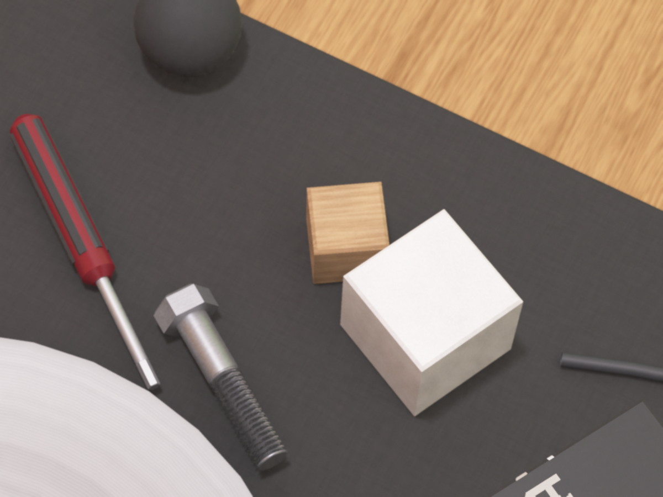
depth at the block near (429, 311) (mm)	663
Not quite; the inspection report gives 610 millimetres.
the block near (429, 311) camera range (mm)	610
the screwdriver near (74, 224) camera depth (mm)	651
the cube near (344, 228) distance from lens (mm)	639
